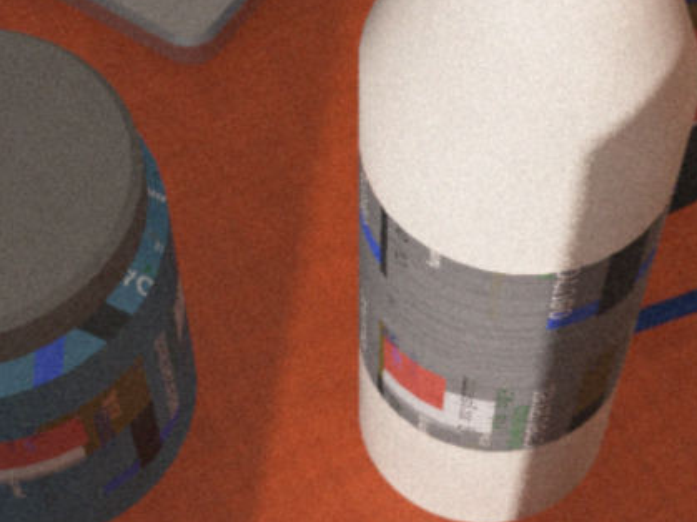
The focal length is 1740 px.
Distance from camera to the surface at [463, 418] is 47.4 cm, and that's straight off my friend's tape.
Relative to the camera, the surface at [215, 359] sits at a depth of 56.5 cm.
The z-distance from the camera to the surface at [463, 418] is 47.4 cm.
